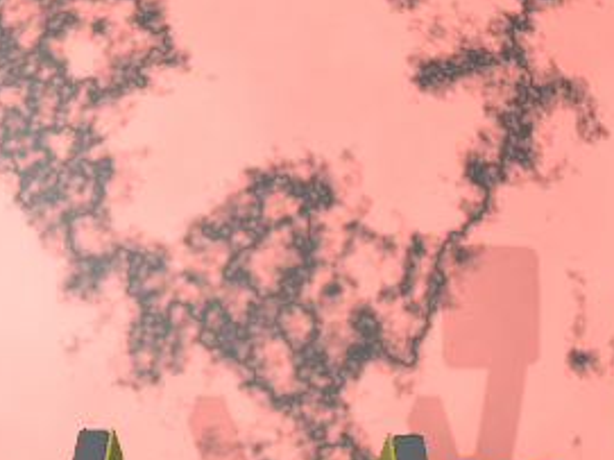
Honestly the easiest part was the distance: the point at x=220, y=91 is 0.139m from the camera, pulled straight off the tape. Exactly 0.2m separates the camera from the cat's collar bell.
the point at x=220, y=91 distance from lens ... 0.139m
